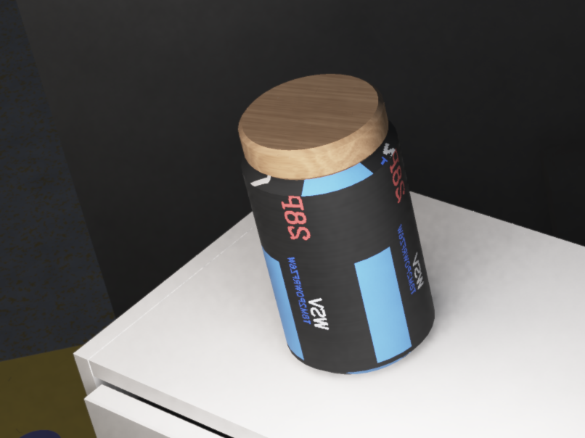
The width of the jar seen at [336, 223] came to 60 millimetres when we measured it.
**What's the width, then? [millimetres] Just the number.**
60

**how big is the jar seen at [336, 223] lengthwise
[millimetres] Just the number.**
119

